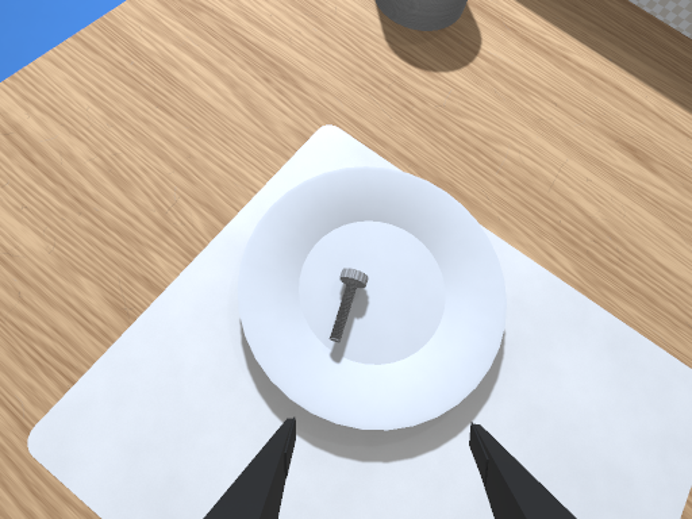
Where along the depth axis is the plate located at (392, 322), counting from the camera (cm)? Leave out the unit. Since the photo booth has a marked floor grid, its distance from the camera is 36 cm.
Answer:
36
